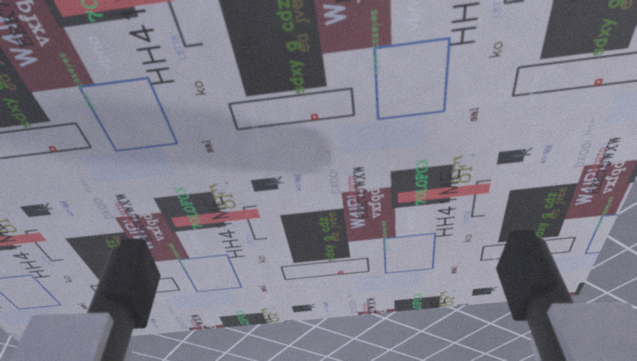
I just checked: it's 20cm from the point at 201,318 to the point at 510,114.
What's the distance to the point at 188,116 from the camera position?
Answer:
17cm from the camera.
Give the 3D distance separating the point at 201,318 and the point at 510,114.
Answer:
According to the information above, 20cm.
